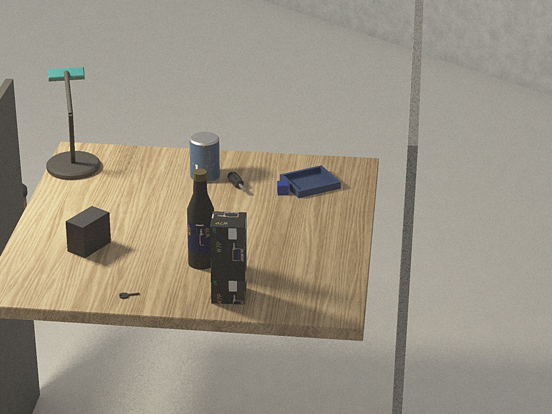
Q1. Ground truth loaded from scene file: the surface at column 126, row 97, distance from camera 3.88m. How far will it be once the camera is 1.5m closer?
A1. It works out to 2.38m.

